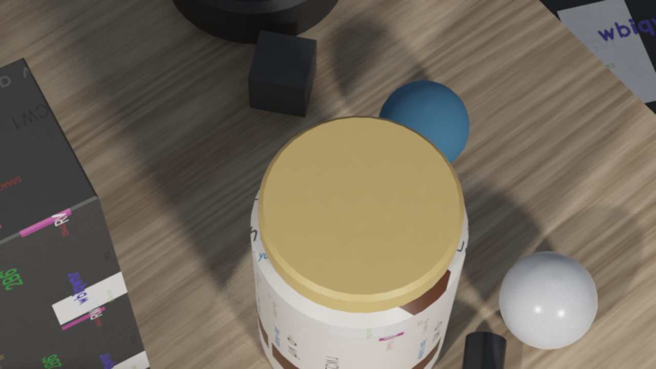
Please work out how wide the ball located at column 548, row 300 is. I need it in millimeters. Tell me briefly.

The ball located at column 548, row 300: about 42 mm.

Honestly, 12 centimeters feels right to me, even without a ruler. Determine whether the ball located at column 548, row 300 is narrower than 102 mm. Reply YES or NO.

YES

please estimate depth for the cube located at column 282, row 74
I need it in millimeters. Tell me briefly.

I'd say 655 mm.

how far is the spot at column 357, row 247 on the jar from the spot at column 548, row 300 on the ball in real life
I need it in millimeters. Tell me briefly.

Estimated: 119 mm.

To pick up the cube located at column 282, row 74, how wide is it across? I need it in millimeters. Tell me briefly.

It measures about 31 mm.

